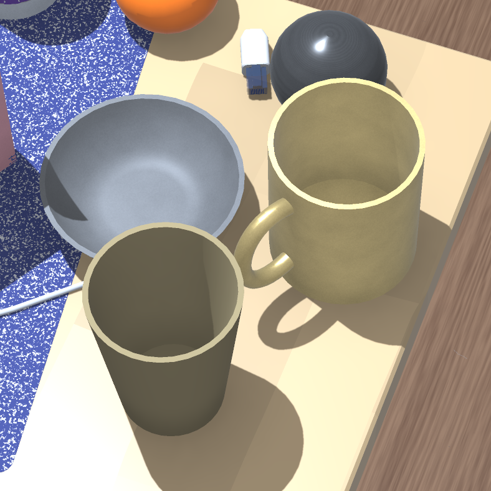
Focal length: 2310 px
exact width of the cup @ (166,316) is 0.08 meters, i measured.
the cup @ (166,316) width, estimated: 0.08 meters
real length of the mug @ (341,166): 0.13 meters
